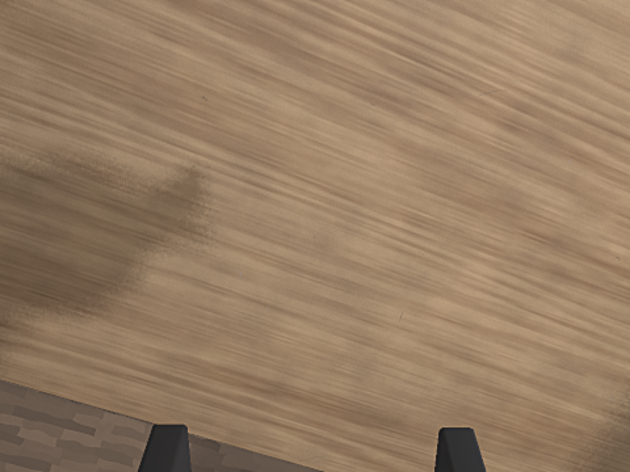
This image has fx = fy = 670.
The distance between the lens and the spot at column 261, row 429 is 54 cm.
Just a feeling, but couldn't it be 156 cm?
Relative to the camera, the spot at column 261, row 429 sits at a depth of 54 cm.
